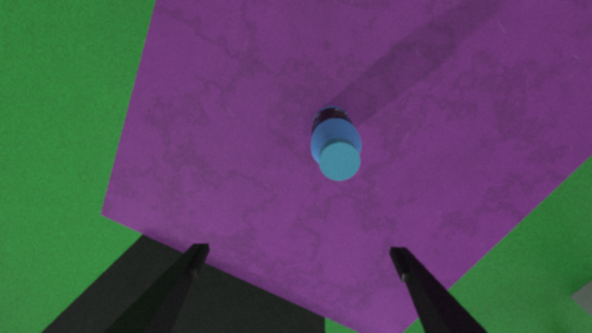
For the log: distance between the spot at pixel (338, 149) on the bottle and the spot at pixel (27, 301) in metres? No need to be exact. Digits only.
2.51
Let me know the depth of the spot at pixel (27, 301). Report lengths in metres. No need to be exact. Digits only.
1.69
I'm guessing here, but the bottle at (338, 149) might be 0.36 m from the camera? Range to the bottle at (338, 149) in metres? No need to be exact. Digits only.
0.19
